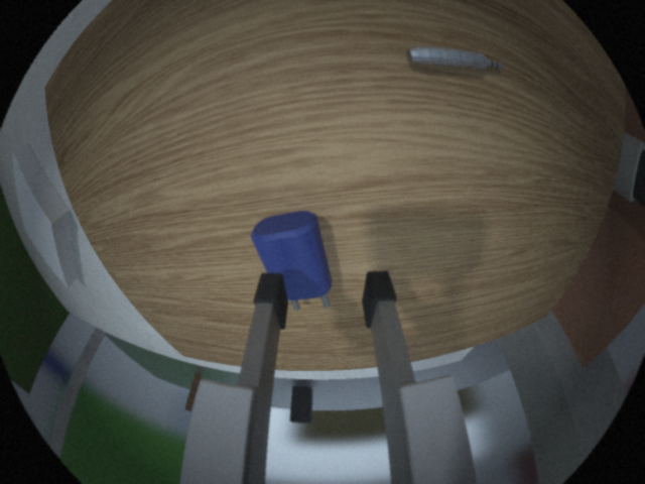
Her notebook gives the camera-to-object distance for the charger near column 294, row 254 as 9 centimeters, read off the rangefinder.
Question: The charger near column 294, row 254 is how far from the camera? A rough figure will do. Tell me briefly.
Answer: That's given as 9 centimeters.

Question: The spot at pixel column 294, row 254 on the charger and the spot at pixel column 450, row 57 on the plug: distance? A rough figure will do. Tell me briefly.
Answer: 11 centimeters

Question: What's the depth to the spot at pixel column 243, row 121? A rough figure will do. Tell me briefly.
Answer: 8 centimeters from the camera.

